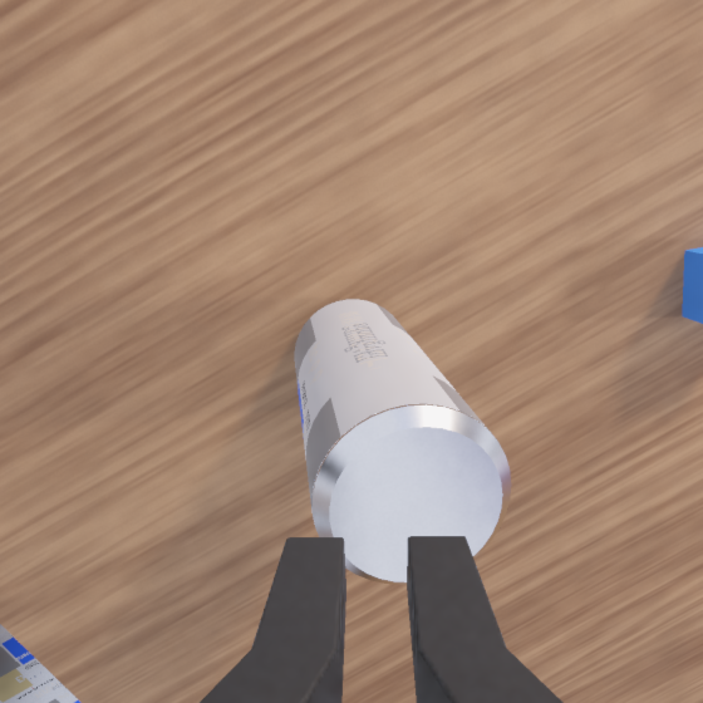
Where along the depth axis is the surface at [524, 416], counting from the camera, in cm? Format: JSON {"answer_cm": 30}
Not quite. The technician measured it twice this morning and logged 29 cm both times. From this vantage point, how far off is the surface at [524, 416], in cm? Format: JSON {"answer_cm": 29}
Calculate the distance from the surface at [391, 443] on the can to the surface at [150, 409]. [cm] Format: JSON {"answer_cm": 16}
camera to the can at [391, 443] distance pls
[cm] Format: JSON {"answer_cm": 14}
